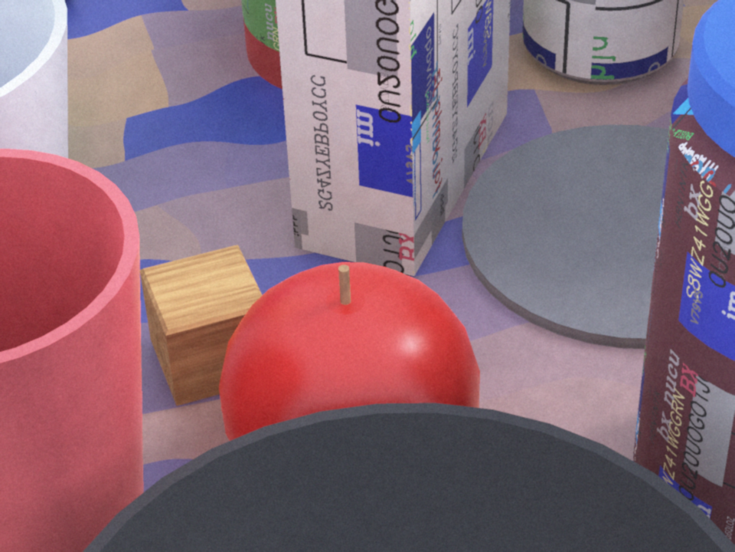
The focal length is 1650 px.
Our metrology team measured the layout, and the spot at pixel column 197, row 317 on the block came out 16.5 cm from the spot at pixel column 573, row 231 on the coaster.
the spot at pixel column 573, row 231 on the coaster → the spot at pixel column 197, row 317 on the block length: 16.5 cm
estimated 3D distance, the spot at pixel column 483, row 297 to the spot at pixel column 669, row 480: 13.6 cm
